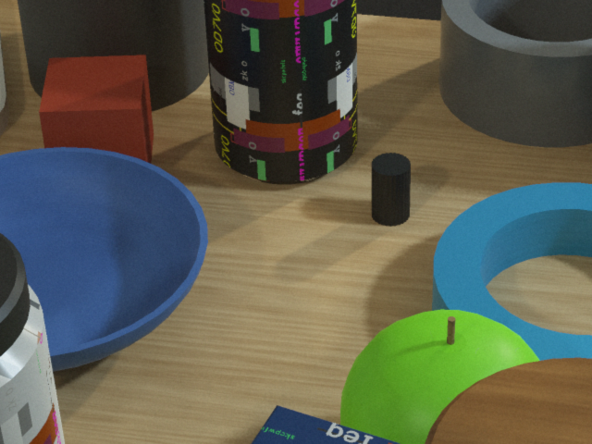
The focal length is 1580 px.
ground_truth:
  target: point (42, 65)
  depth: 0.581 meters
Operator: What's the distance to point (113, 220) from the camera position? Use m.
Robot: 0.521 meters
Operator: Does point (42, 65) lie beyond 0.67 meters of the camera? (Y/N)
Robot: N
